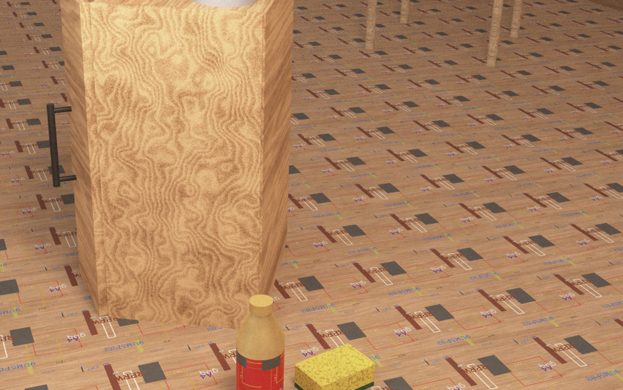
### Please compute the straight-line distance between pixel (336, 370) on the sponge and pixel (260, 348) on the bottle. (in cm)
14.6

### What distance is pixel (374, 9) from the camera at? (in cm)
284.1

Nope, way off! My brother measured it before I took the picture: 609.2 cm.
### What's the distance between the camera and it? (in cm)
609.2

